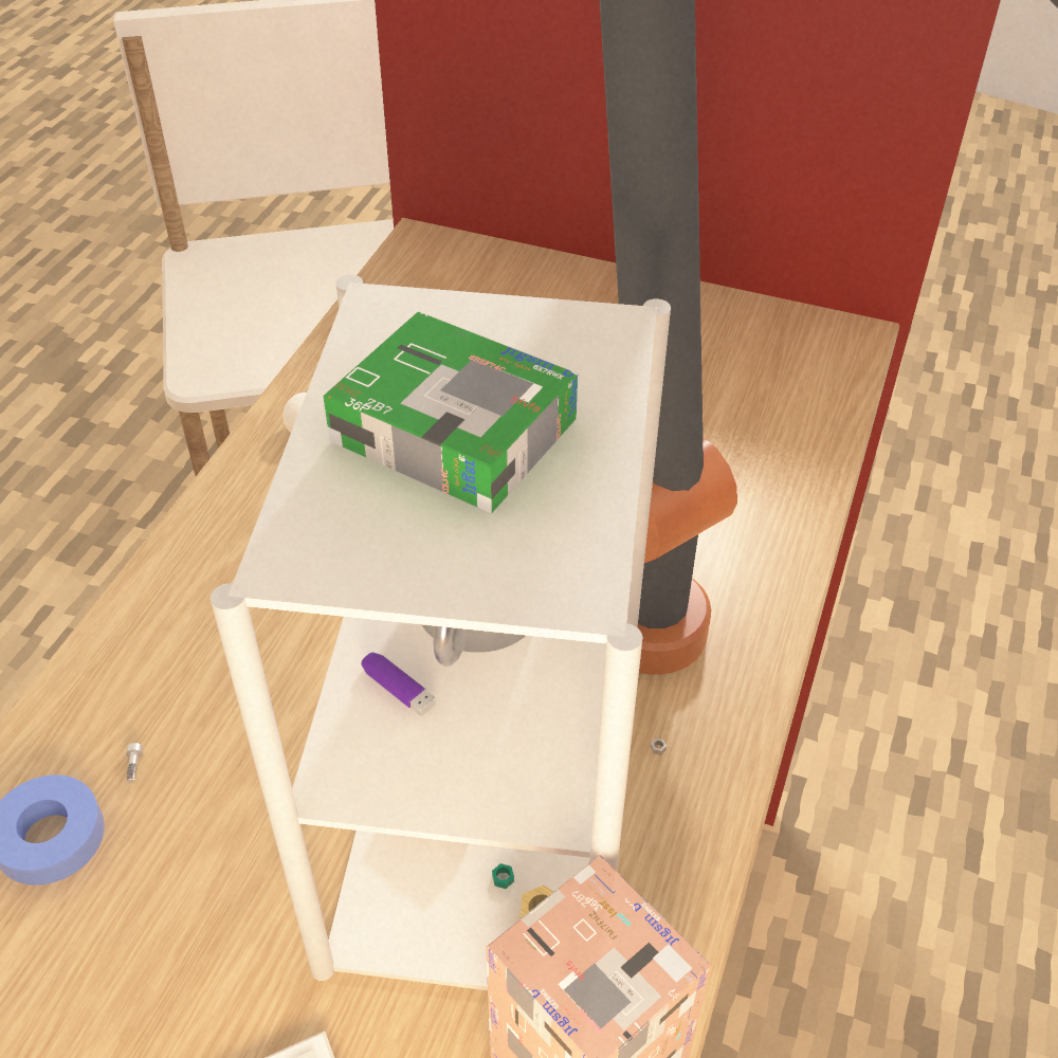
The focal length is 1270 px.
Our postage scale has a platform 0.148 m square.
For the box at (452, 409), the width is 0.094 m.
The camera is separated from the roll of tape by 0.802 m.
